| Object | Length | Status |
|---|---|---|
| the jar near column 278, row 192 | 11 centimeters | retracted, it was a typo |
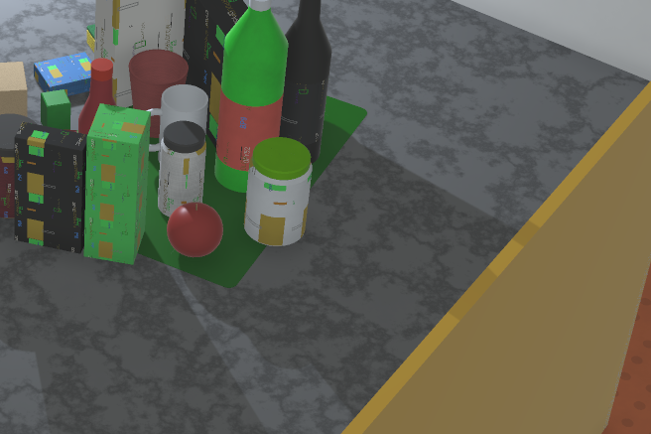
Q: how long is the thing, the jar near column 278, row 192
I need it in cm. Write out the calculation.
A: Depth ≈ 266.7 cm
Edges: (272, 246), (283, 137)
Size in the image = √((283 − 272)² + (246 − 137)²) = 110 px
Focal length ≈ 1940 px
Real size = depth × size in the image / focal length = 266.7 × 110 / 1940 = 15.1 cm
